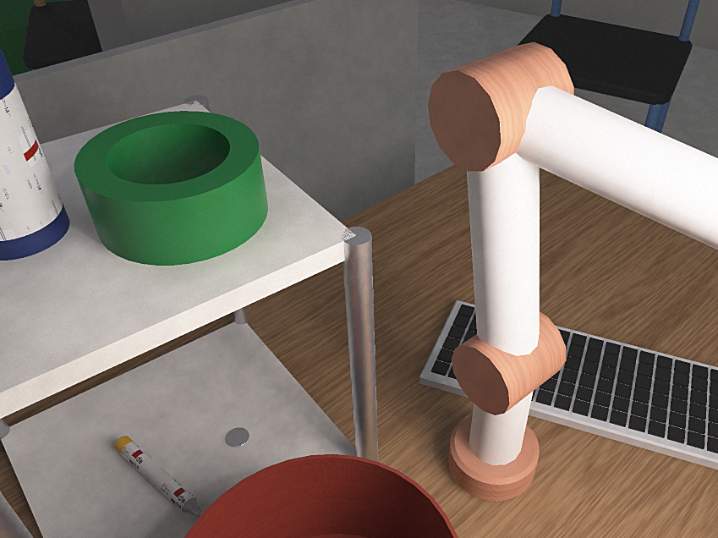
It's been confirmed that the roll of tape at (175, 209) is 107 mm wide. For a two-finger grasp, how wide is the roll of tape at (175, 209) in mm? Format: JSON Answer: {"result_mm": 107}
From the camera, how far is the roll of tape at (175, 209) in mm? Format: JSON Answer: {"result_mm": 399}
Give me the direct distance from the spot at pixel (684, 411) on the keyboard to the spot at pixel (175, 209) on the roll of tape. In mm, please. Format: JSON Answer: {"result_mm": 531}
